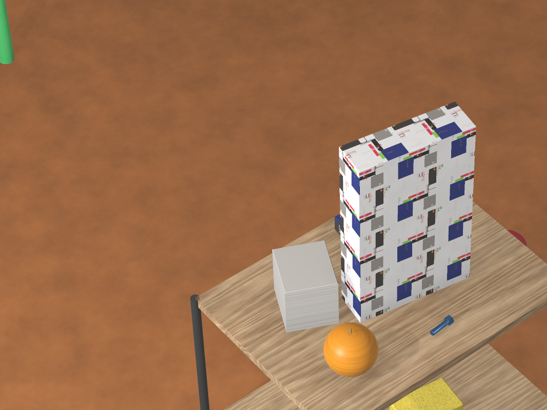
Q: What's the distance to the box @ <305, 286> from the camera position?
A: 10 feet
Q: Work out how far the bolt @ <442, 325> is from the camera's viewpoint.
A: 10 feet
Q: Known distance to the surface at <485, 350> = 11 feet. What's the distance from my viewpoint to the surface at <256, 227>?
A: 12 feet
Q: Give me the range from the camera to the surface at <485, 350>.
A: 11 feet
